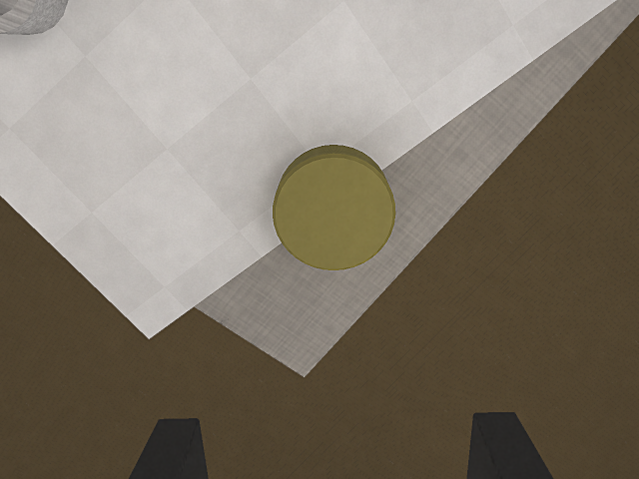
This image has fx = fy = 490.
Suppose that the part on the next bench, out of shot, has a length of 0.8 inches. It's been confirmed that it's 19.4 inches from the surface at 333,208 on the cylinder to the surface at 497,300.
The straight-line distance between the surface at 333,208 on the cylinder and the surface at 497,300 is 19.4 inches.
